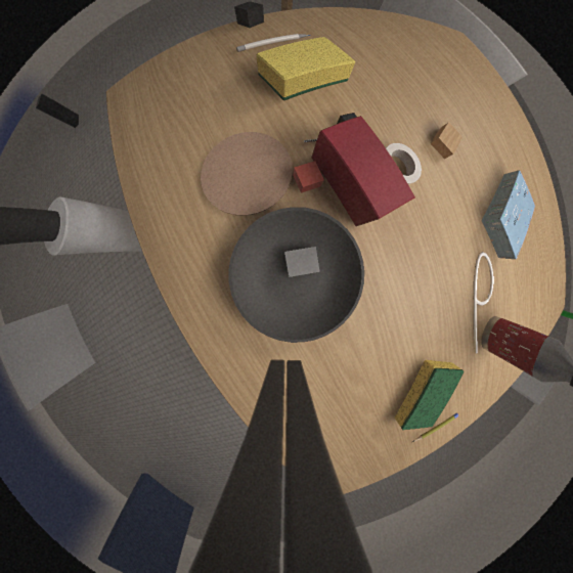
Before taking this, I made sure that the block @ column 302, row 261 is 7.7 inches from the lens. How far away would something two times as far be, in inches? 15.4 inches
